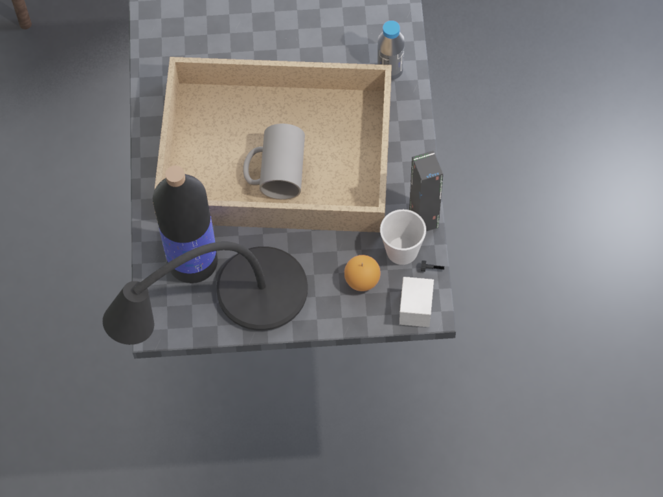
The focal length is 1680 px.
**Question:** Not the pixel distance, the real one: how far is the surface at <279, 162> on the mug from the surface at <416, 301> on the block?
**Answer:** 1.2 feet

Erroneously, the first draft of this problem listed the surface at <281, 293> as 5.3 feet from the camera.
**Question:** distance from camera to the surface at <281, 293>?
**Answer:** 9.4 feet

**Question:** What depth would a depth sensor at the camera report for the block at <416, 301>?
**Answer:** 9.3 feet

